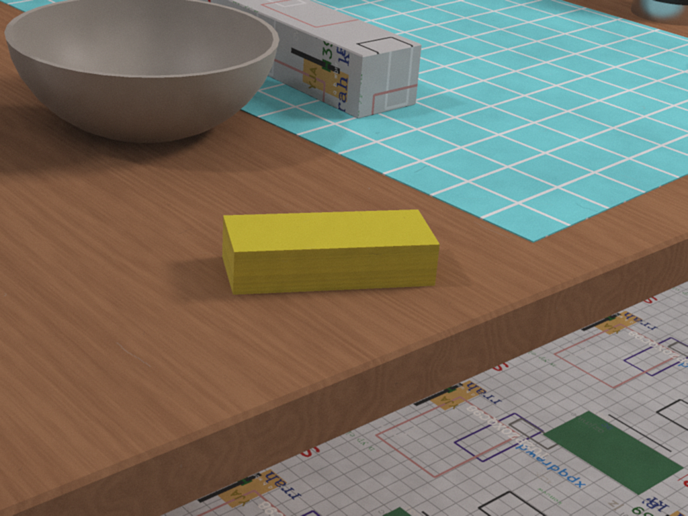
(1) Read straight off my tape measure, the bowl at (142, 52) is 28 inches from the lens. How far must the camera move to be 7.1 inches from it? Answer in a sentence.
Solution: That comes to 20.9 inches.
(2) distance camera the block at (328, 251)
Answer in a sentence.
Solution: The block at (328, 251) is at a depth of 20.1 inches.
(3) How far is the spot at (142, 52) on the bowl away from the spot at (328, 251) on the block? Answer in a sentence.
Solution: A string stretched from the spot at (142, 52) on the bowl to the spot at (328, 251) on the block would measure 10.1 inches.
